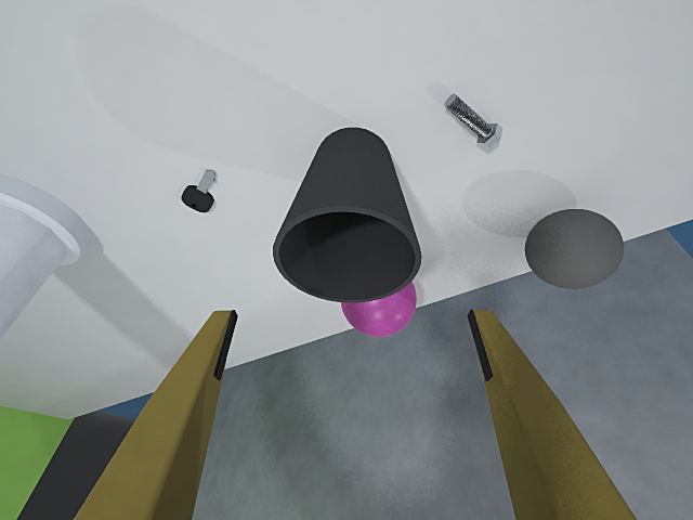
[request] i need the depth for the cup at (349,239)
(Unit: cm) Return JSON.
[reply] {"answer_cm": 20}
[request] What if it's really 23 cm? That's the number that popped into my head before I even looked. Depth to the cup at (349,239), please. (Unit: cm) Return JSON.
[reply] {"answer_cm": 20}
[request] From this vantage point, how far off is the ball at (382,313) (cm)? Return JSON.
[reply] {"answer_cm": 23.9}
